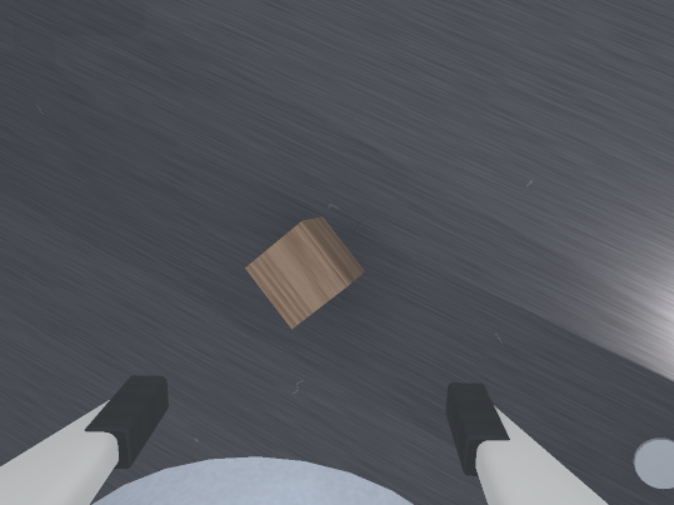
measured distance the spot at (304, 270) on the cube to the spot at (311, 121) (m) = 0.07
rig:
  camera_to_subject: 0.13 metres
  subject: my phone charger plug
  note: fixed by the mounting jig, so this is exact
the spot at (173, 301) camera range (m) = 0.255
